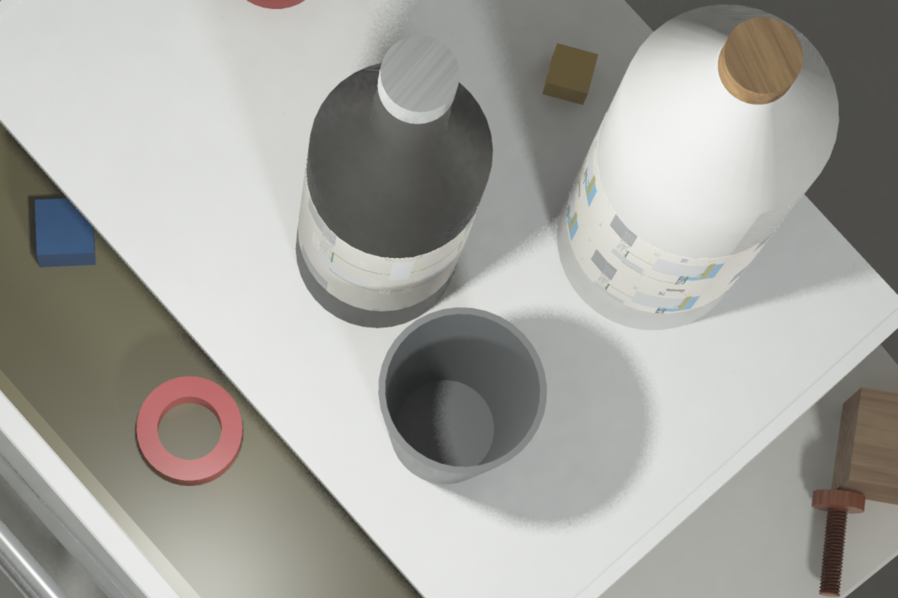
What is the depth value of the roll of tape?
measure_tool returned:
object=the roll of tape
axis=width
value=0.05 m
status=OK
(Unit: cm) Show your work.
Physical span: about 5.0 cm, as given
Edge pixels: (136, 431), (242, 431)
Apparent span = 242 - 136 = 106 px
Focal length: about 3220 px
Depth = focal length * physical span / apparent span = 3220 * 5.0 / 106 = 151.9 cm
